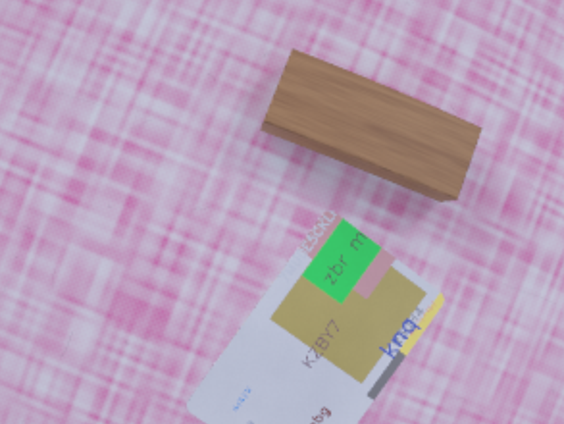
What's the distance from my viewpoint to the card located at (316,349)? Roughly 23.5 centimetres.
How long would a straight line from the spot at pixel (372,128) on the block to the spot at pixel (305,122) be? It's about 2.2 centimetres.
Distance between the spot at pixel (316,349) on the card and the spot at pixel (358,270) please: About 3.1 centimetres apart.
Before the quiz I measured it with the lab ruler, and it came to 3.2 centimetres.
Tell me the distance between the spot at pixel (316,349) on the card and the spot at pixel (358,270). 3.2 centimetres
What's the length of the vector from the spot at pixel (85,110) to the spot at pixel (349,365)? It comes to 13.1 centimetres.
